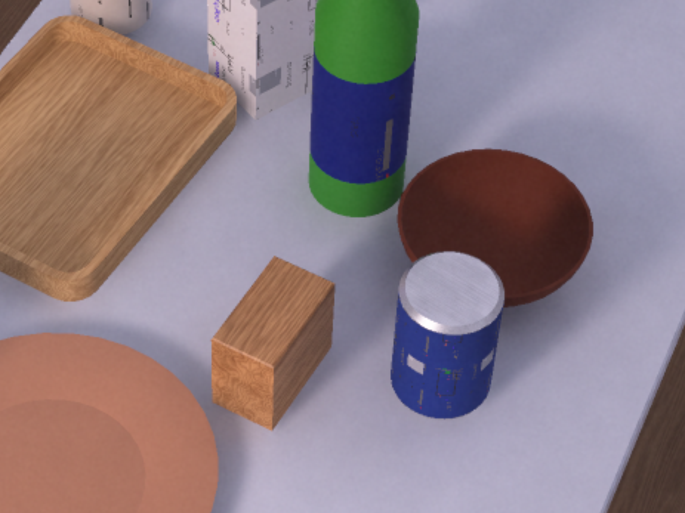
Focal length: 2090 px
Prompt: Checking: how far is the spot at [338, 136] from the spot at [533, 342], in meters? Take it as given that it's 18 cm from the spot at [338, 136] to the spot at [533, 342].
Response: 0.18

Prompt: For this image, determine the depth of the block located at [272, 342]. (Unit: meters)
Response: 1.24

